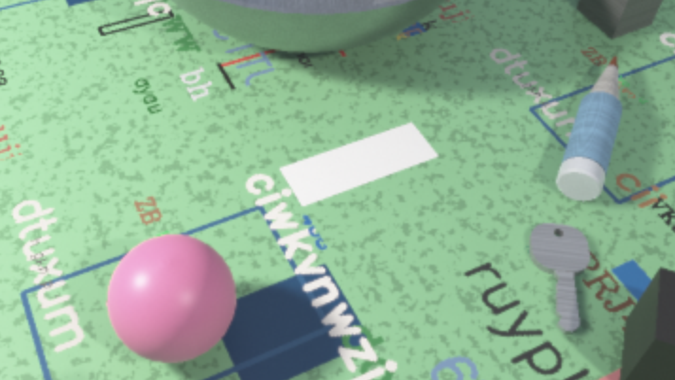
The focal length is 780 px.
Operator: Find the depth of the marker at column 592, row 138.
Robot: approx. 13 inches
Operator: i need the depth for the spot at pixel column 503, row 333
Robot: approx. 11.4 inches
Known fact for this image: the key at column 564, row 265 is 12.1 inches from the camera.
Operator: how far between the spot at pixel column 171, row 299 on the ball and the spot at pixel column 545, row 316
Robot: approx. 5.5 inches
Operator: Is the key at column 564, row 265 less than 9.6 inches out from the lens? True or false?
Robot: false
